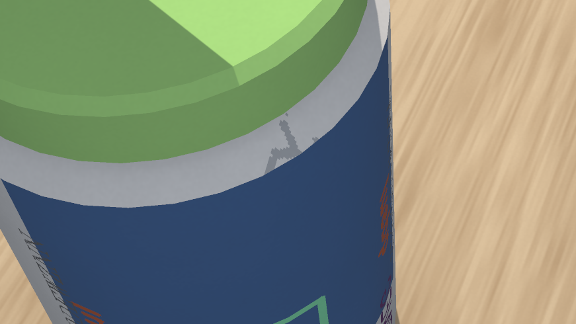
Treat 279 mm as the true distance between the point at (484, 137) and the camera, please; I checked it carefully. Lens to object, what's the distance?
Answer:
279 mm
